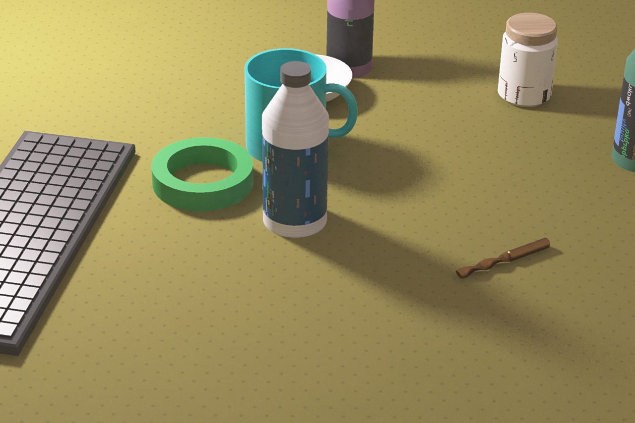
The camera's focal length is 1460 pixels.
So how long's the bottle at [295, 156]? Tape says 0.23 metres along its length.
It's 0.23 metres long.
